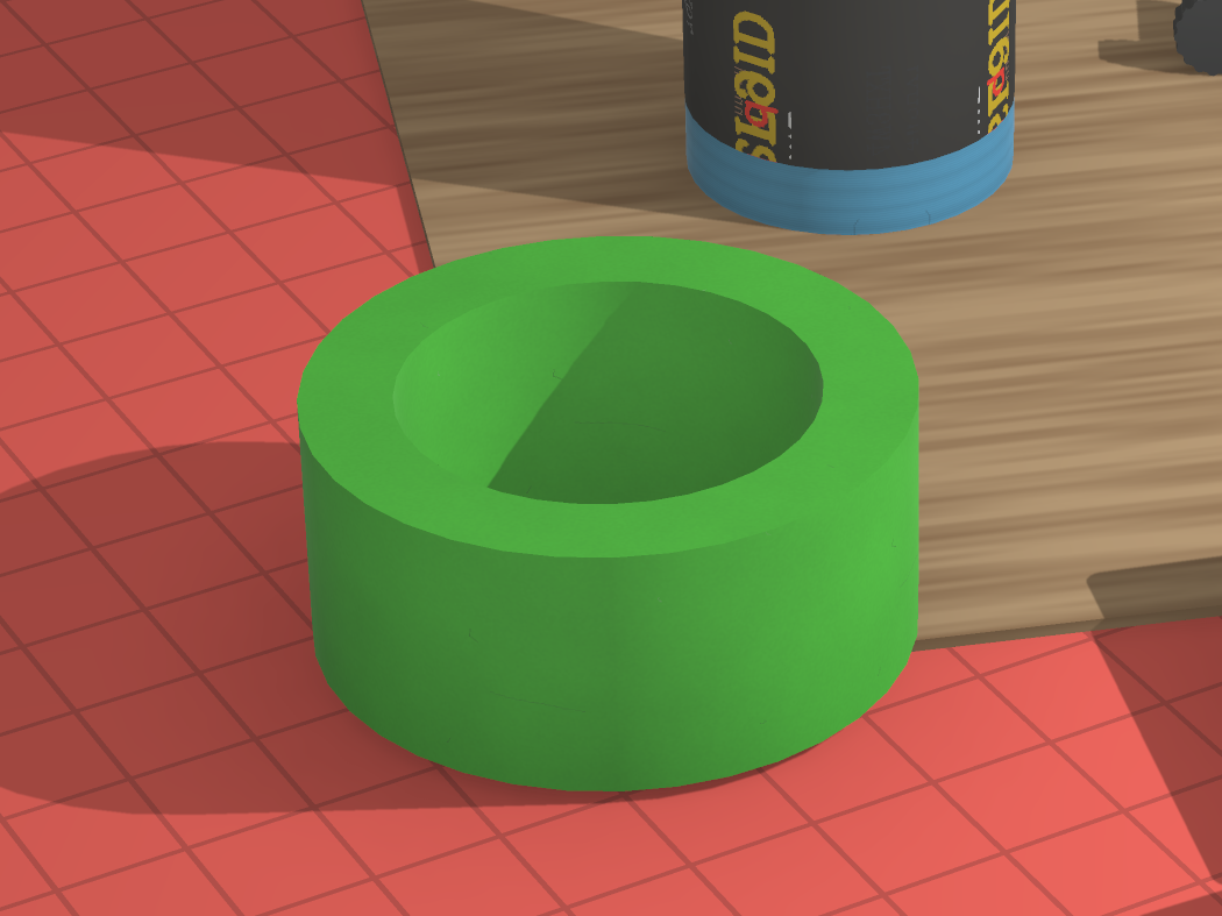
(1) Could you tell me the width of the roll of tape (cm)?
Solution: 10.7 cm.
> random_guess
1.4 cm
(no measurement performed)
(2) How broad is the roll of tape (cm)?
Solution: 10.7 cm.
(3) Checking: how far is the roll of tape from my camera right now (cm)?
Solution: 92.4 cm.
